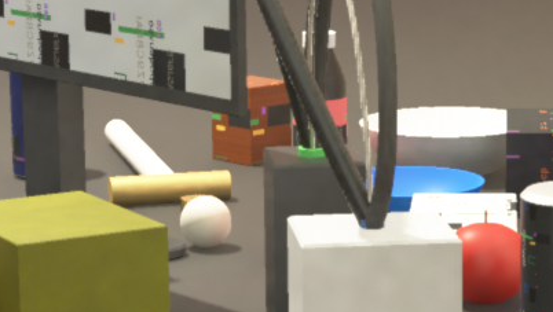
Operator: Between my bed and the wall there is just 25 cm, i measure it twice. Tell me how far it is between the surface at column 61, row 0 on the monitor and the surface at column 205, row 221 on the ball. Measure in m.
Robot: 0.22
